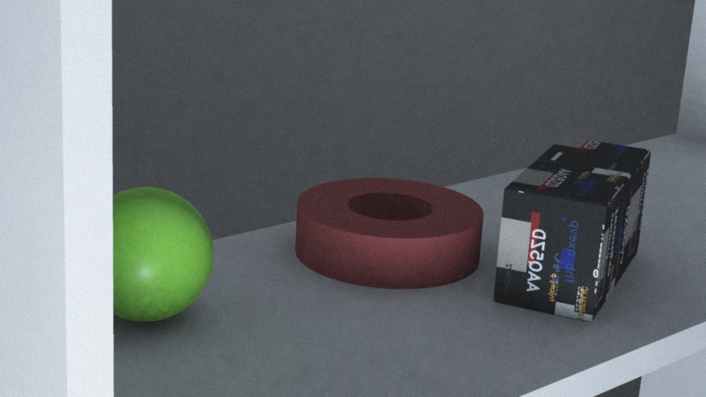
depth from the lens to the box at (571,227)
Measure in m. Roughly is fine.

0.41

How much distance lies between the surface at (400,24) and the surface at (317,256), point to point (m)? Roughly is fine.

2.67

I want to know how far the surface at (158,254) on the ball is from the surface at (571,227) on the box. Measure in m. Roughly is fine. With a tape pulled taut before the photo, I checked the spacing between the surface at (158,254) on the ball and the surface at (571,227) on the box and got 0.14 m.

0.14

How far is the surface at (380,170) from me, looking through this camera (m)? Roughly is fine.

3.3

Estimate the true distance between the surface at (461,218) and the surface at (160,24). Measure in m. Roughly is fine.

3.15

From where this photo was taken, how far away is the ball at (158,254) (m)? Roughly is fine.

0.39

